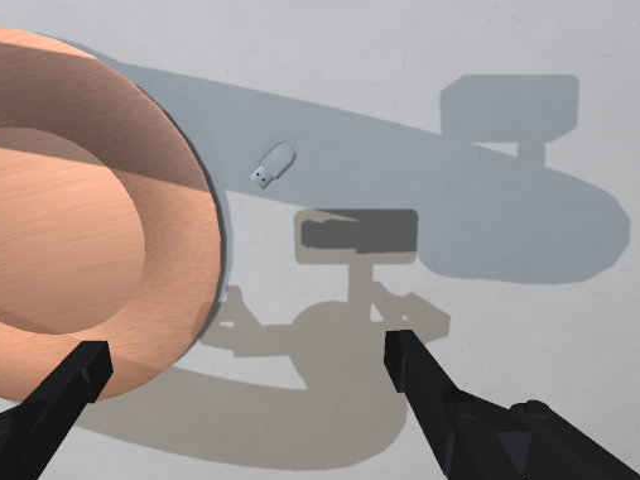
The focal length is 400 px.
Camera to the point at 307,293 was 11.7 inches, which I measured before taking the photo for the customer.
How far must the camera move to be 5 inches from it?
Going by the figure you gave, it's 6.7 inches.
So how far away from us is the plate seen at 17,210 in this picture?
The depth is 9.8 inches.
